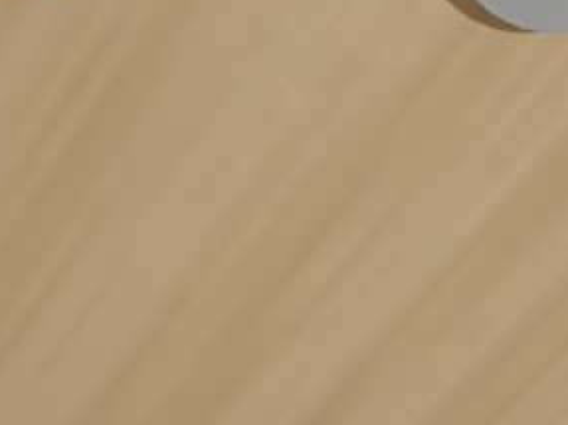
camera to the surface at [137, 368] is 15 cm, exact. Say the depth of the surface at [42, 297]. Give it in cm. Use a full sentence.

Along the camera's viewing axis, the surface at [42, 297] is 14.4cm out.

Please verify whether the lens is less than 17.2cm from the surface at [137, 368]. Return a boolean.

True

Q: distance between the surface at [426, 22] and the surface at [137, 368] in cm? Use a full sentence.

As the crow flies, the surface at [426, 22] to the surface at [137, 368] is 6cm.

